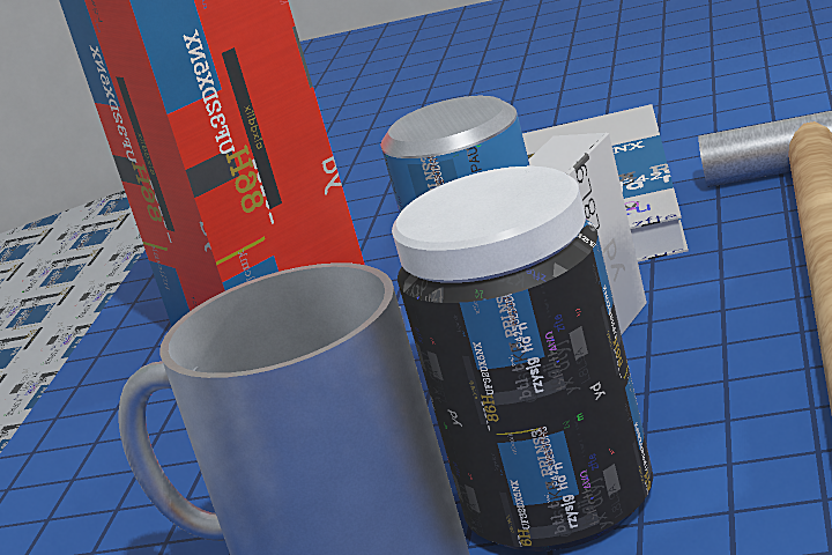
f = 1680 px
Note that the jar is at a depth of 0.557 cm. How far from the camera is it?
Roughly 0.557 m. The 0.557 cm figure must have the wrong number or unit.
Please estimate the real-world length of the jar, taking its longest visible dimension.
0.134 m
